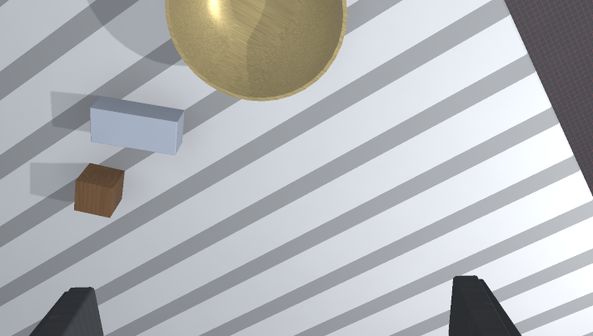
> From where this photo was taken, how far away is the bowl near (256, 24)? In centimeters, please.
44.1 cm.
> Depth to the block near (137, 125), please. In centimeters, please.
46.4 cm.
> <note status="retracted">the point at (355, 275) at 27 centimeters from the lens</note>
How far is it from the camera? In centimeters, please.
57.1 cm.
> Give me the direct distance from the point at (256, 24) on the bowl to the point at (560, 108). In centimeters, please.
92.8 cm.
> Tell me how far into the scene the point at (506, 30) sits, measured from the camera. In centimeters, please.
43.7 cm.
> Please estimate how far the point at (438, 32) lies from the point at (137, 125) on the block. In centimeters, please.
27.1 cm.
